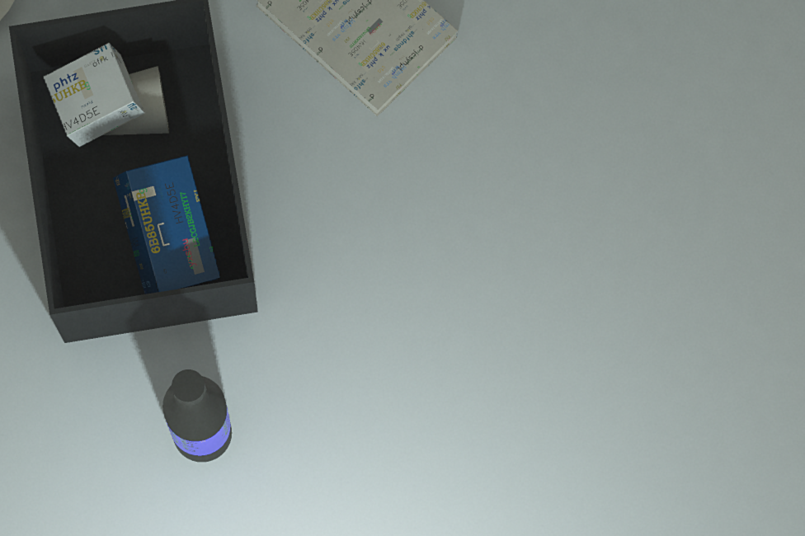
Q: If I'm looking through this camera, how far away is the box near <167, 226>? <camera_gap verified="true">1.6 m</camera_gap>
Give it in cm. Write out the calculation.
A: Distance = 160.0 cm (as stated)
Answer: 160.0 cm
